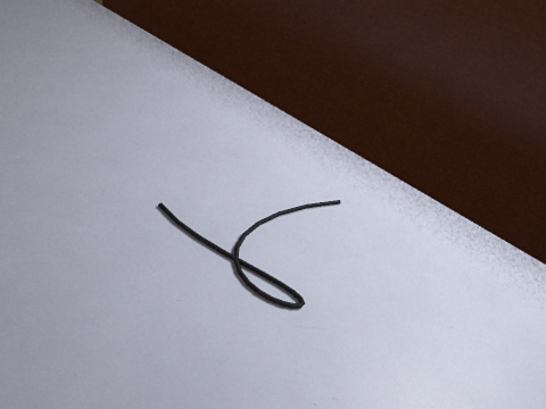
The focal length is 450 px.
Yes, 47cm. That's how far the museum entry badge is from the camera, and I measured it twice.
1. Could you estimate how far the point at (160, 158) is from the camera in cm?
52.7cm
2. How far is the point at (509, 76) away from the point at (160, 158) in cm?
56.3cm
